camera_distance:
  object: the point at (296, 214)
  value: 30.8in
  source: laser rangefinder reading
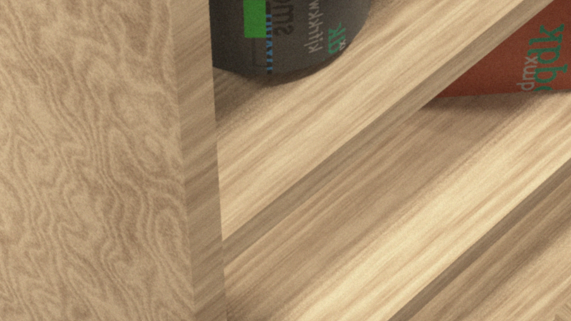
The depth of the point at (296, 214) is 30.8in.
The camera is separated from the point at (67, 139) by 23.7in.
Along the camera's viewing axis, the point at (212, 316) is 24.4in out.
